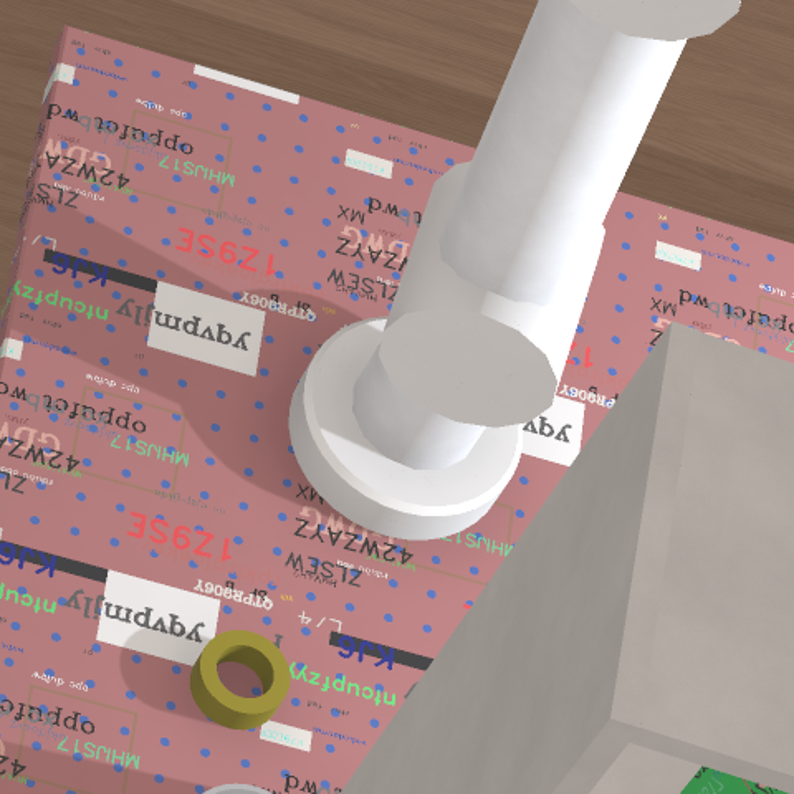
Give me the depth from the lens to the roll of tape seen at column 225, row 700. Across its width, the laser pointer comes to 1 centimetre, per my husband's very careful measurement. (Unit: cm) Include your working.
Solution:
Physical size ≈ 5.0 cm
Edges: (200, 653), (279, 706)
Apparent size = √((279 - 200)² + (706 - 653)²) = 95 px
Focal length ≈ 5080 px
Depth = focal length × physical size / apparent size = 5080 × 5.0 / 95 = 267.4 cm
